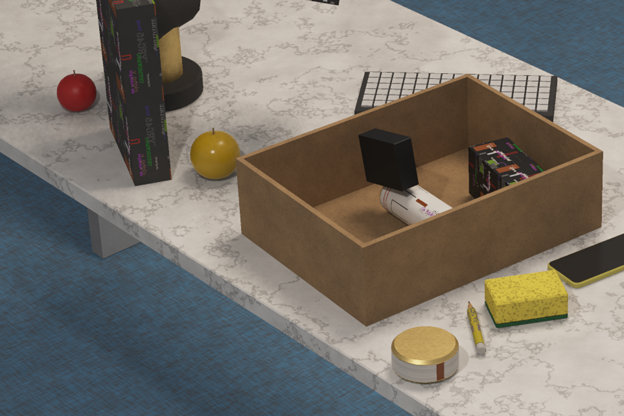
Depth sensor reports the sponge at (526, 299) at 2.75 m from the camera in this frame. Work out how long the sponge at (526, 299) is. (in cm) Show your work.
Depth = 275.0 cm (your figure)
Edges: (485, 304), (567, 293)
Size in the image = √((567 - 485)² + (304 - 293)²) = 83 px
Focal length ≈ 2230 px
Physical size = depth · size in the image / focal length = 275.0 · 83 / 2230 = 10.2 cm
